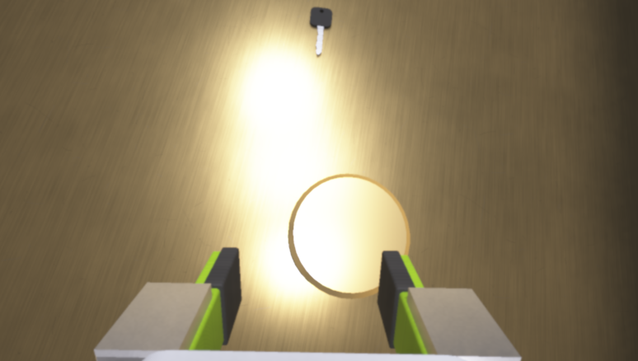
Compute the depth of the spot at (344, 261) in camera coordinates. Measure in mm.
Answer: around 214 mm
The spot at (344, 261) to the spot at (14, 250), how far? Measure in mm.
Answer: around 233 mm
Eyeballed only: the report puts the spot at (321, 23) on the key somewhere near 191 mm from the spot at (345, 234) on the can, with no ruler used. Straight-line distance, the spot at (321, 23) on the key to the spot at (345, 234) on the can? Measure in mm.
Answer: around 200 mm
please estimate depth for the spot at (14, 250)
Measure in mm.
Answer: around 227 mm
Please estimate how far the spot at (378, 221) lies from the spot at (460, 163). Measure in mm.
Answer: around 107 mm
